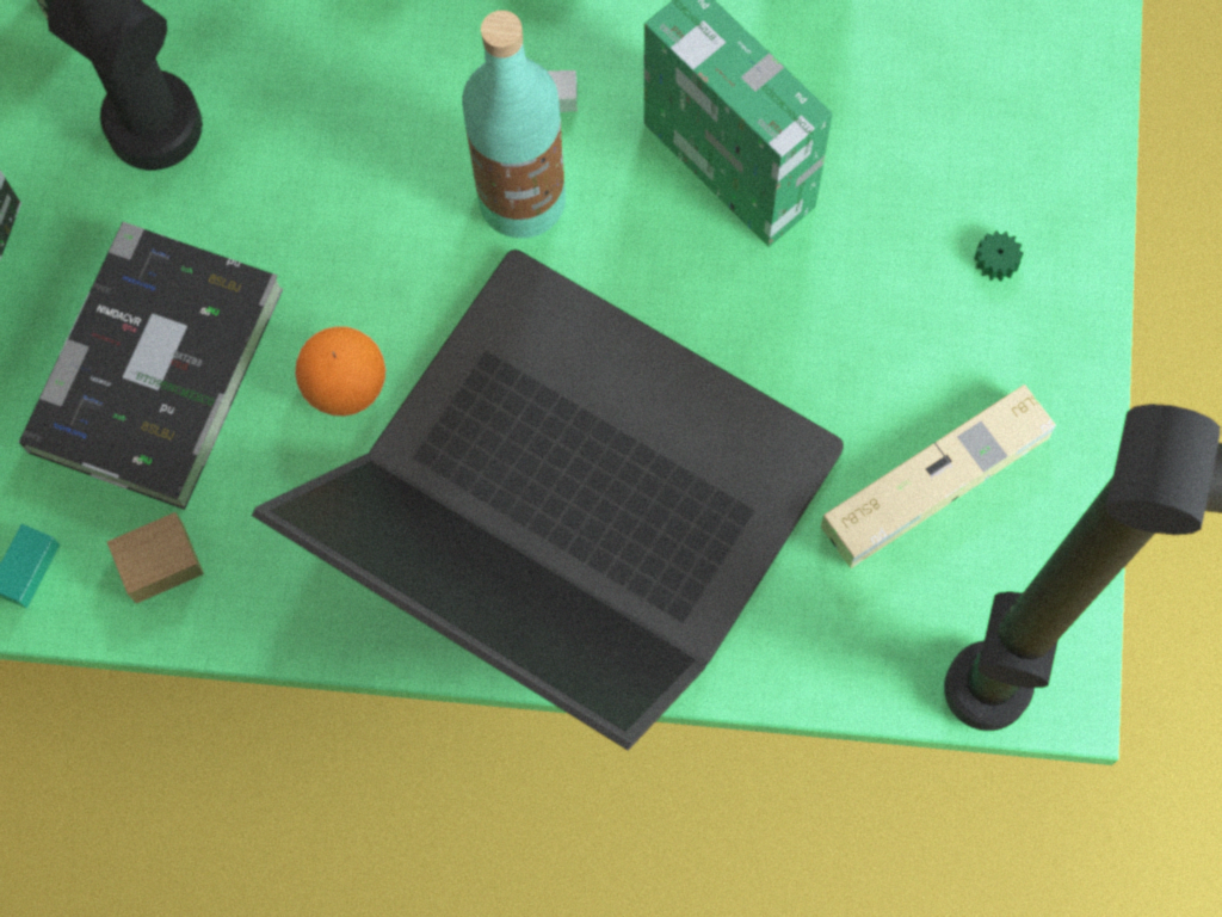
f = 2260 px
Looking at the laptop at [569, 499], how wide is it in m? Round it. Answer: 0.3 m
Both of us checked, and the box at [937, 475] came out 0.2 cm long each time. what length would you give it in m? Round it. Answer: It looks closer to 0.2 m, so I'd double-check that 0.2 cm.
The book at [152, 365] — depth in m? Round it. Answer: 1.9 m
